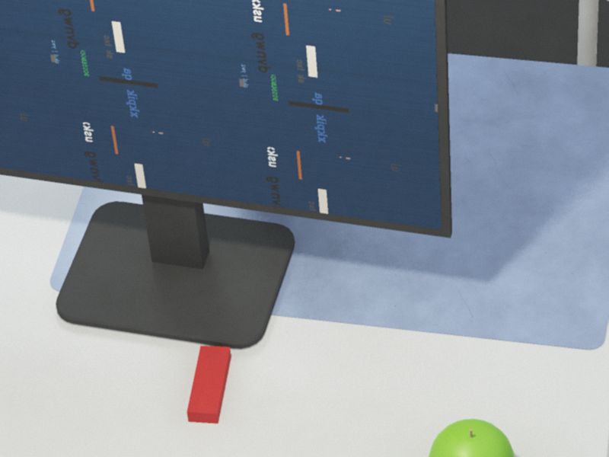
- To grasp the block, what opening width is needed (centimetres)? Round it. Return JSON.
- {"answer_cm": 3}
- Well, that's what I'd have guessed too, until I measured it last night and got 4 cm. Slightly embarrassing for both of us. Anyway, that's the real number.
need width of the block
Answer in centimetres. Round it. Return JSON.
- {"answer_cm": 4}
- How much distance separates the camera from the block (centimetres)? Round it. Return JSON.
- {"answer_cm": 294}
